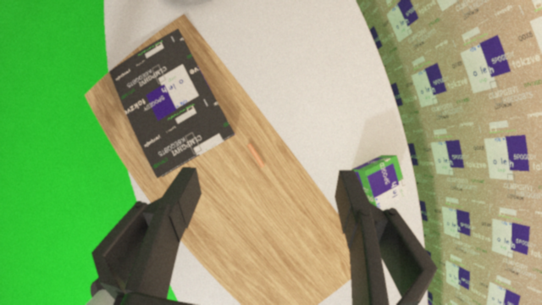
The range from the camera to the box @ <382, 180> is 38.6 centimetres.
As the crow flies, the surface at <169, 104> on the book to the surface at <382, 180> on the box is 37.3 centimetres.
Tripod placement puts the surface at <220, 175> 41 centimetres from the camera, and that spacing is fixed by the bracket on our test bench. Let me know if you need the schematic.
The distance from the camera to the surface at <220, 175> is 41 centimetres.
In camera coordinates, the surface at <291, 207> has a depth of 42.2 centimetres.
